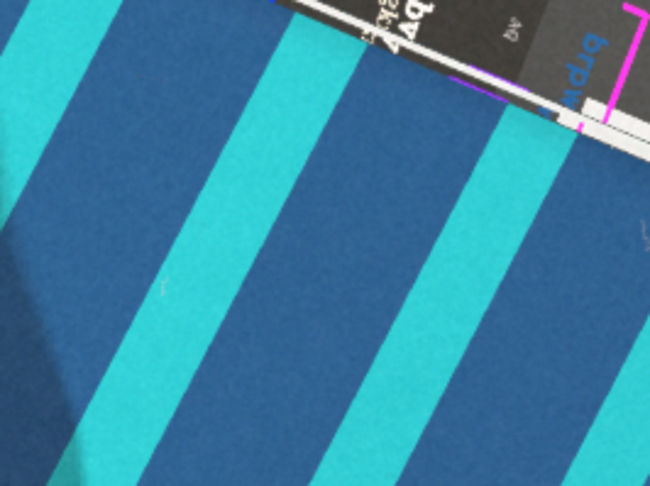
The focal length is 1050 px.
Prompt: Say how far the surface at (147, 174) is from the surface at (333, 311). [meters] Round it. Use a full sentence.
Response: The 3D distance between the surface at (147, 174) and the surface at (333, 311) comes to 0.04 metres.

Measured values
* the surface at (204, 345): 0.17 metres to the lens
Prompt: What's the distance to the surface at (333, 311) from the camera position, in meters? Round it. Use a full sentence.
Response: In camera coordinates, the surface at (333, 311) has a depth of 0.18 metres.

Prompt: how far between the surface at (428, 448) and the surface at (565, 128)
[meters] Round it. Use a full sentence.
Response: The segment joining the surface at (428, 448) and the surface at (565, 128) has a length of 0.06 metres.

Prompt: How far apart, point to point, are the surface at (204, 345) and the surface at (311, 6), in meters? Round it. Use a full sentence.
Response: Measured point to point, the surface at (204, 345) and the surface at (311, 6) are 0.06 metres apart.

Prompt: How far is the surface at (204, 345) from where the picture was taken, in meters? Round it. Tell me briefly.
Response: The scene depth at the surface at (204, 345) is 0.17 metres.

